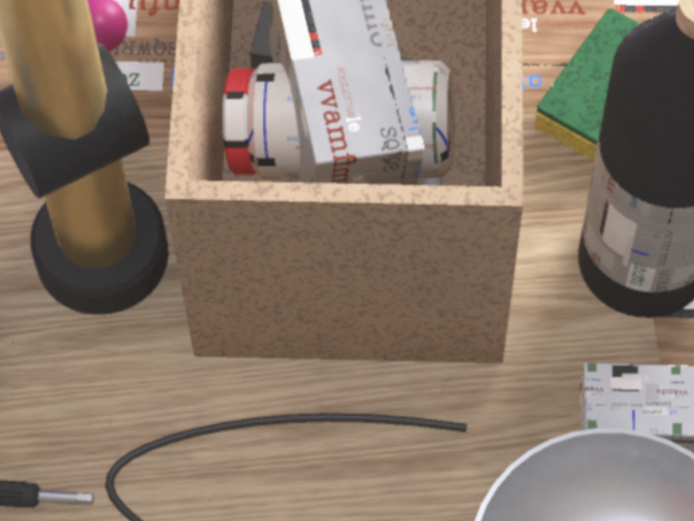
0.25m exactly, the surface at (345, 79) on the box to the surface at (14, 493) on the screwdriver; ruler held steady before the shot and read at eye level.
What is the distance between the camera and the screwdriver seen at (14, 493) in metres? 1.04m
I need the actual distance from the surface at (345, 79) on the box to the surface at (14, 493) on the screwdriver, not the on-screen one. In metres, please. 0.25m
